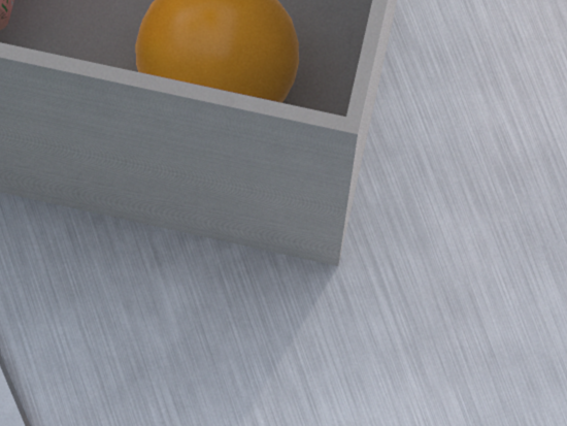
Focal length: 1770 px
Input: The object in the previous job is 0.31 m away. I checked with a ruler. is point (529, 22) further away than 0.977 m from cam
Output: No.
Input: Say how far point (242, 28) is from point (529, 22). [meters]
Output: 0.147 m.
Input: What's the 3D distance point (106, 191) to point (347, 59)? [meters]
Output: 0.132 m.
